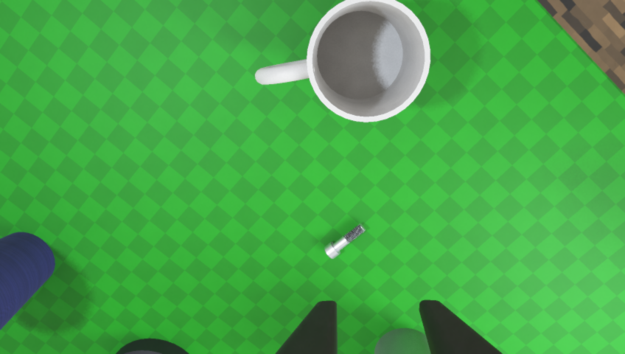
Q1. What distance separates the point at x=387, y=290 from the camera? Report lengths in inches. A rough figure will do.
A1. about 15 inches

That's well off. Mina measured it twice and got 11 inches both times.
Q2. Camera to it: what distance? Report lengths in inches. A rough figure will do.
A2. 11 inches

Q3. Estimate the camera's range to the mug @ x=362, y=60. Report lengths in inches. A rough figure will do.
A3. about 9 inches

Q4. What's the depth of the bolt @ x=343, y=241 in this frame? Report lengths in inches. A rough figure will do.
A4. about 10 inches

